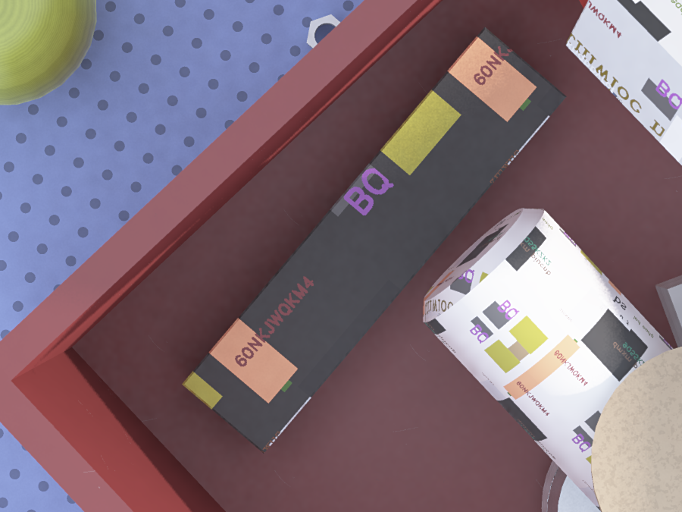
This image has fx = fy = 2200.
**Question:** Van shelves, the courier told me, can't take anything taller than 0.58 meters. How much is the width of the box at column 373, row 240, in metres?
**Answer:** 0.044

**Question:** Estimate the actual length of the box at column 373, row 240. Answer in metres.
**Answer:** 0.194

